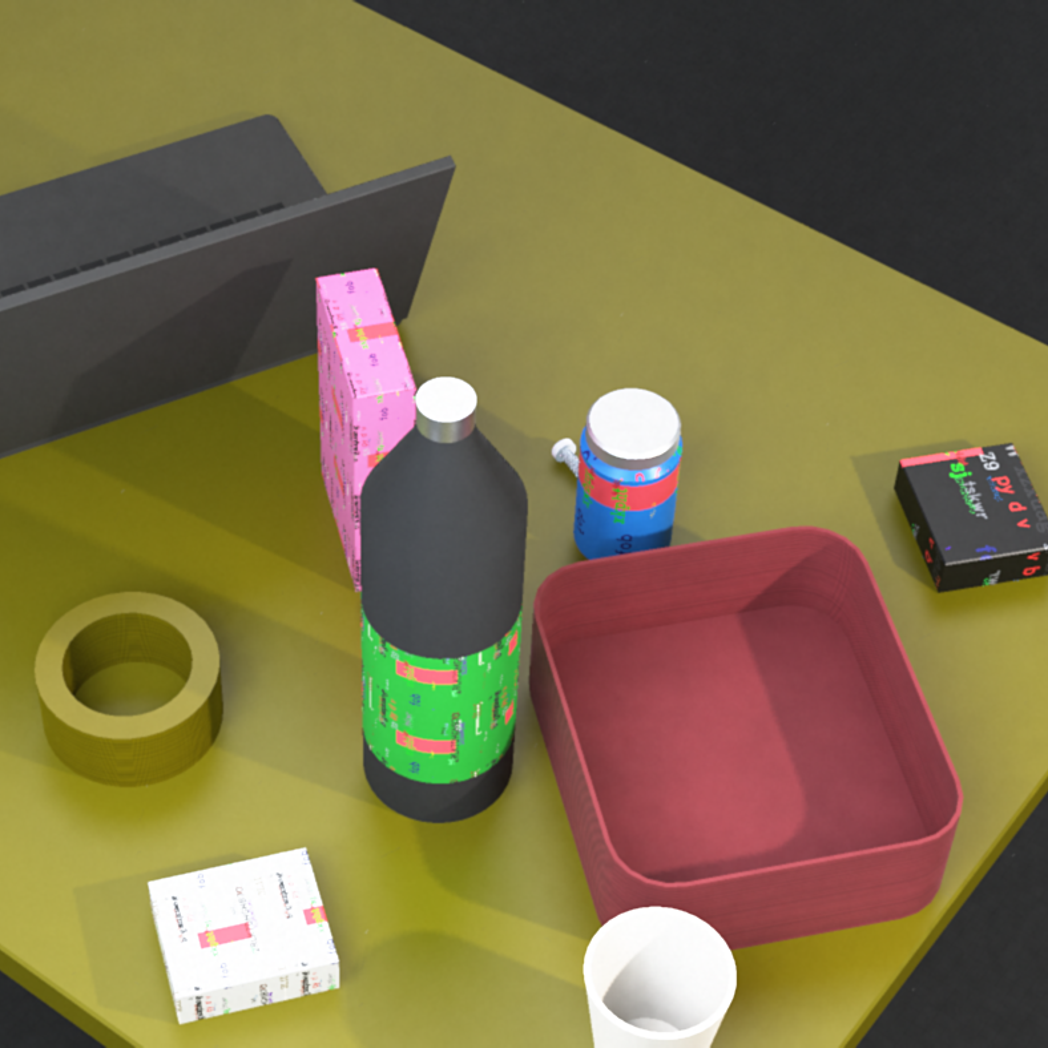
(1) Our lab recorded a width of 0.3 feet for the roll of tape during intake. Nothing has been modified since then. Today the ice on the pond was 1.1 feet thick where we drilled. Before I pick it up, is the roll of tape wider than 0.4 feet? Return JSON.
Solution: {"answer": false}
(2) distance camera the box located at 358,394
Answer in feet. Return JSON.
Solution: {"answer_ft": 4.5}
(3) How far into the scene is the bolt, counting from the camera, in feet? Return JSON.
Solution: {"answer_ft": 5}
